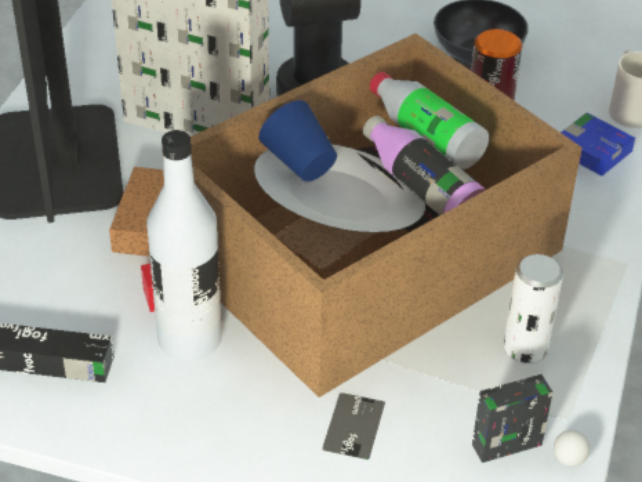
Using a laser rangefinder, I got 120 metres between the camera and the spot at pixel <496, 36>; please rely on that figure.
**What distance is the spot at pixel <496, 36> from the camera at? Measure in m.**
120 metres can't be right. It looks like about 1.87 metres.

